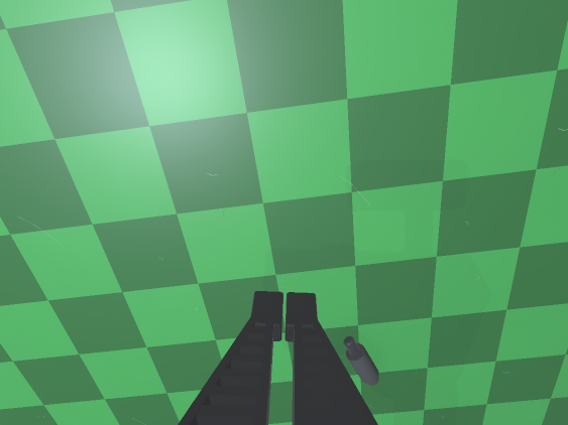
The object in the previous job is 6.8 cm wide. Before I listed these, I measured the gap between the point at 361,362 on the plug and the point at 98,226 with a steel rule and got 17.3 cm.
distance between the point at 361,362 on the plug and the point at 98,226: 17.3 cm.
